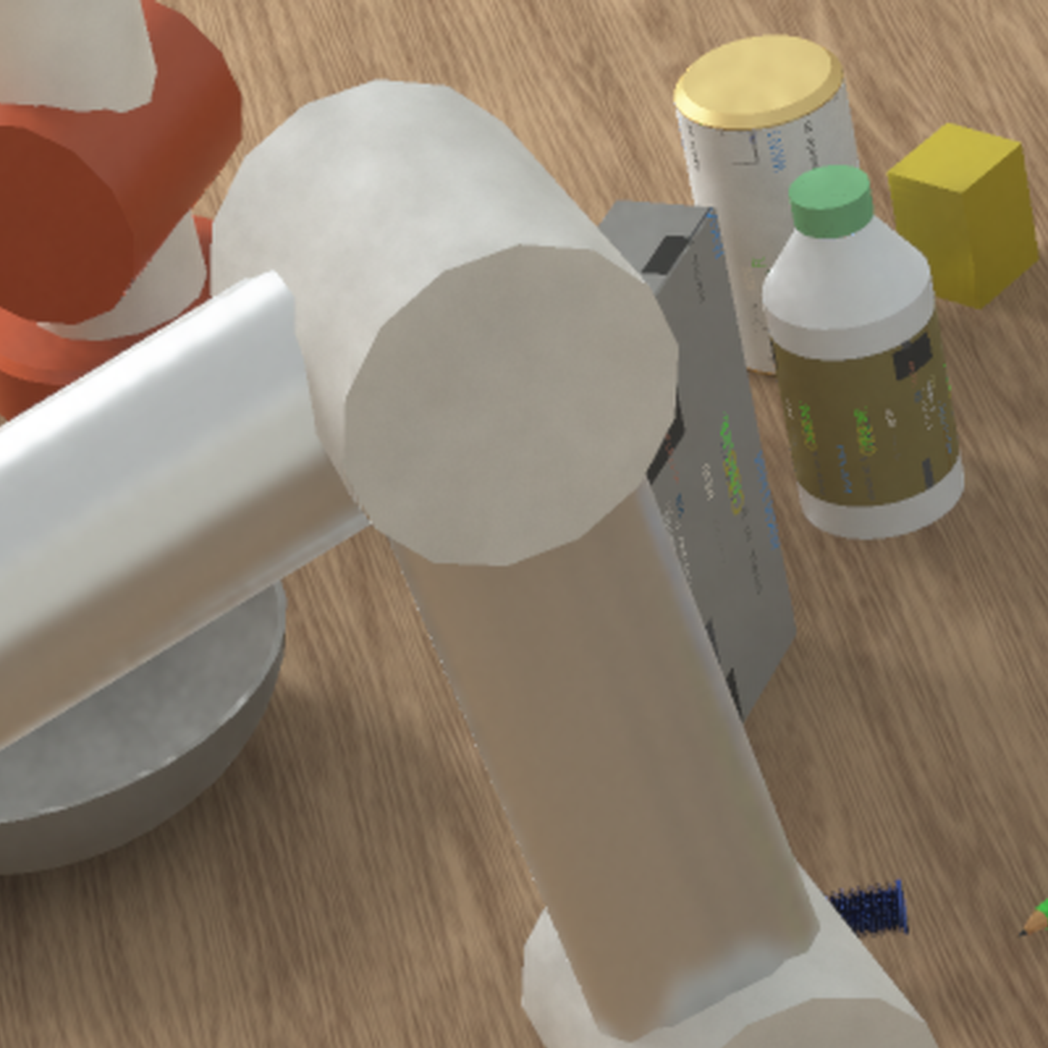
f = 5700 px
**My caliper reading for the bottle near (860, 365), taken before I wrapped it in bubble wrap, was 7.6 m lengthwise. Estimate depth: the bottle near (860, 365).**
2.11 m

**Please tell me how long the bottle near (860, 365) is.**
I think there's been a mix-up: it looks like 0.14 m, not 7.6 m.

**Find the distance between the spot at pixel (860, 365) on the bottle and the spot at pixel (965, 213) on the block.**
0.16 m

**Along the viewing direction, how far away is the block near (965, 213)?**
2.24 m

